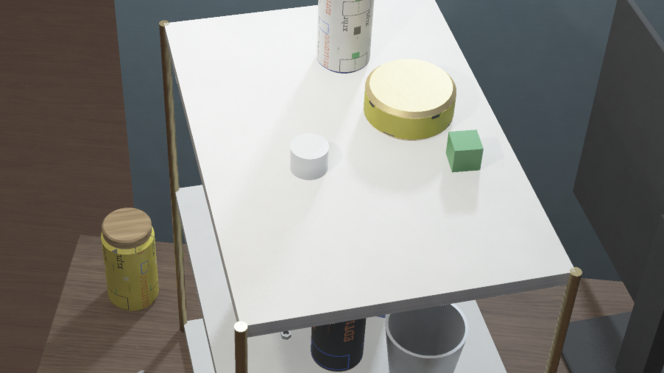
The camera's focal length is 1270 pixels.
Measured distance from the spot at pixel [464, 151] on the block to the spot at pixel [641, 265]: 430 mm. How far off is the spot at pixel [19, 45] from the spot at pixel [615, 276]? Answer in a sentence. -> In the real scene, the spot at pixel [615, 276] and the spot at pixel [19, 45] are separated by 1419 mm, point to point.
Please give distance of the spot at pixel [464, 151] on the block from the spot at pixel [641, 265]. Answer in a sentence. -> As the crow flies, the spot at pixel [464, 151] on the block to the spot at pixel [641, 265] is 430 mm.
